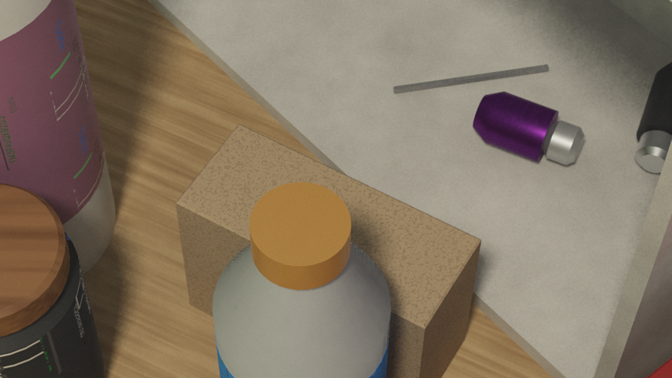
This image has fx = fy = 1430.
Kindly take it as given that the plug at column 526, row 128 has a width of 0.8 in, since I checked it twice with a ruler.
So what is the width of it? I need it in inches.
0.8 in
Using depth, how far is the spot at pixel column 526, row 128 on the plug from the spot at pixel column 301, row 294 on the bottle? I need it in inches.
7.1 in
